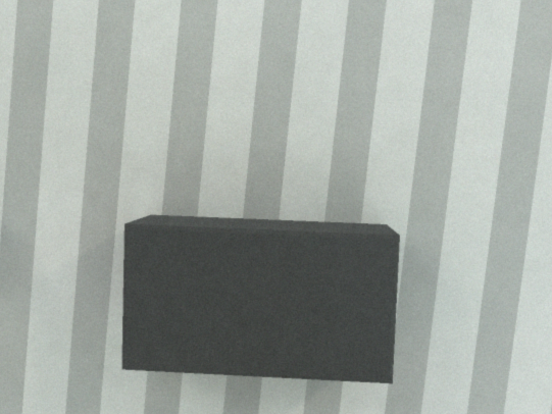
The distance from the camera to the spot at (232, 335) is 14.9 centimeters.
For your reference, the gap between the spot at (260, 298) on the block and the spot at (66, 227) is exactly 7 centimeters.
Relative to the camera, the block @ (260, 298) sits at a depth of 14.2 centimeters.
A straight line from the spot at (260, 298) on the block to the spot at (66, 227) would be 7 centimeters long.
